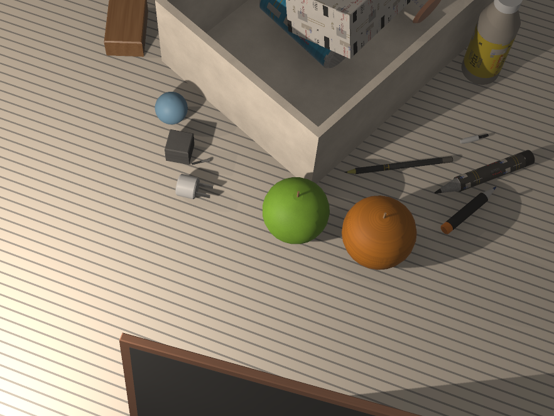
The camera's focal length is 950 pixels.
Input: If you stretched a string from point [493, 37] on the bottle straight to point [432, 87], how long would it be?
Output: About 0.111 m
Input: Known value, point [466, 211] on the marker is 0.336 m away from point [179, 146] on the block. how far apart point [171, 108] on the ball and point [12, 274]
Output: About 0.26 m
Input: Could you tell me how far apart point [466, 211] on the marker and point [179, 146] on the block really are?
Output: 0.336 m
